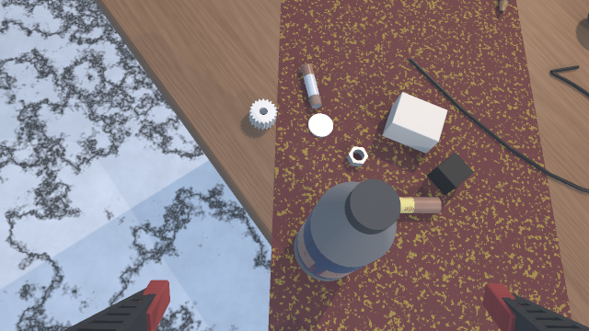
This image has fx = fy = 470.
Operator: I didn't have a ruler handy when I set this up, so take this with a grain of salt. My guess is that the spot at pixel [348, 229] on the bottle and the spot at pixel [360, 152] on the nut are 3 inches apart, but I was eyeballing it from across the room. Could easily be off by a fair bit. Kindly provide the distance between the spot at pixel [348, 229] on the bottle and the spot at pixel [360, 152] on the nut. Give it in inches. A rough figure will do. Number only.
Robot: 6
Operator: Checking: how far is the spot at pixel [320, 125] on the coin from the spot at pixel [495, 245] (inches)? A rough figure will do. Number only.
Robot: 8
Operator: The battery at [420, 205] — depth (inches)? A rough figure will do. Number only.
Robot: 16
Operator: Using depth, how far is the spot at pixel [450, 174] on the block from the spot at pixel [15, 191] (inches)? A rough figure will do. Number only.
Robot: 38
